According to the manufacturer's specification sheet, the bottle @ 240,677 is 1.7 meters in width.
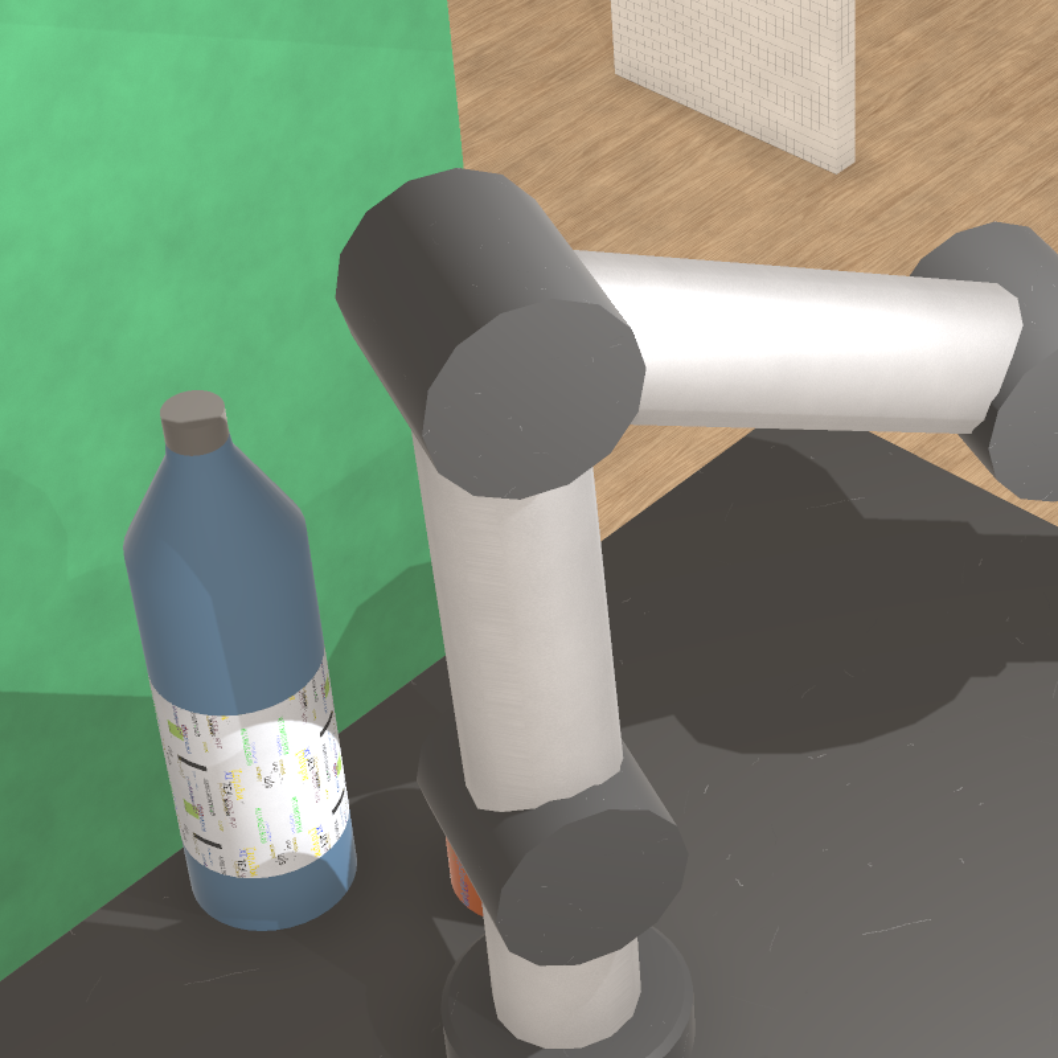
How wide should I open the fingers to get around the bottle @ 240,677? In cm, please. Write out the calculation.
1.7 meters can't be right, so I'll go by the picture.
Distance ≈ 149.1 cm
Edge pixels: (149, 674), (323, 645)
Size in the image = sqrt((323 - 149)^2 + (674 - 645)^2) = 176 px
Focal length ≈ 3020 px
Real size = distance * size in the image / focal length = 149.1 * 176 / 3020 = 8.7 cm
